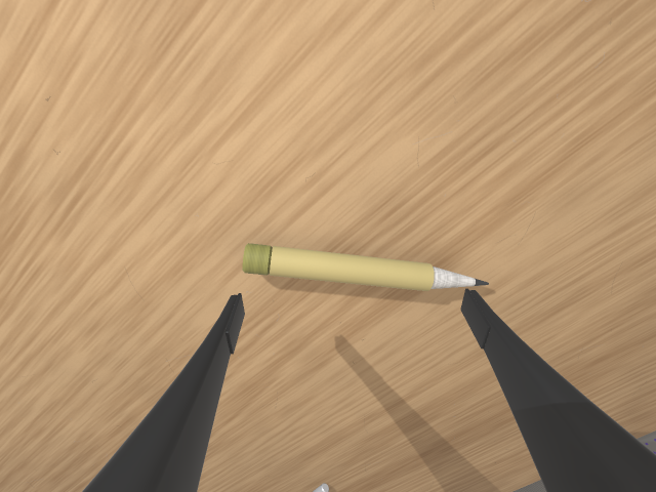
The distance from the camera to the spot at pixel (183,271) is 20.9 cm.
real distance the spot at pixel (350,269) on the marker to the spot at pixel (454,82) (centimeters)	10.9
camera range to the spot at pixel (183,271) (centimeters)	20.9
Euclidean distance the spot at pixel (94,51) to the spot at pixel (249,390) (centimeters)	23.7
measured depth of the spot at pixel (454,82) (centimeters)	16.3
